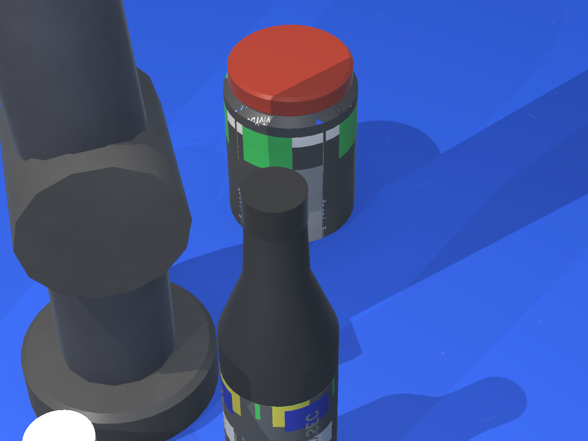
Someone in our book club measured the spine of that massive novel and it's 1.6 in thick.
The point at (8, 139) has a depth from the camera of 25.7 in.
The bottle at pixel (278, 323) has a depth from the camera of 23.4 in.
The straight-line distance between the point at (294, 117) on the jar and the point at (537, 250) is 7.7 in.
